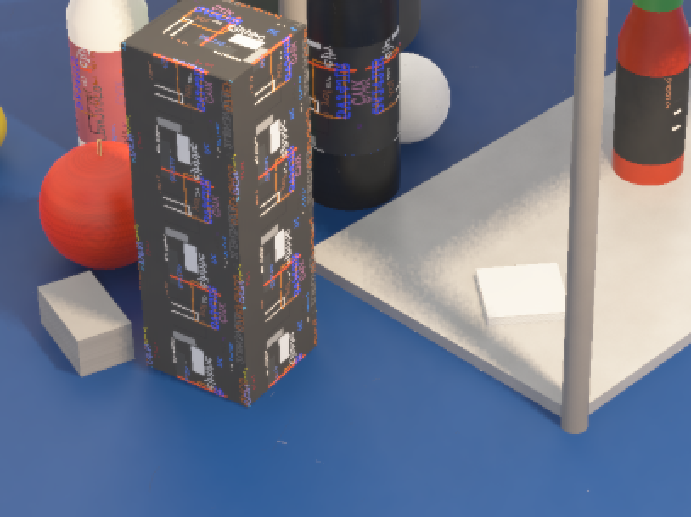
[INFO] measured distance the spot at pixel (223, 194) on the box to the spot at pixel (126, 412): 0.15 m
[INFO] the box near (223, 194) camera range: 1.28 m
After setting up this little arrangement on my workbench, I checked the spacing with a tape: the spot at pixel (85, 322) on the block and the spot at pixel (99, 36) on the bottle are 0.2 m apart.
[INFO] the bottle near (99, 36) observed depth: 1.48 m
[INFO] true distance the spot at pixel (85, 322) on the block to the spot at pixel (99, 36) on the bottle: 0.2 m
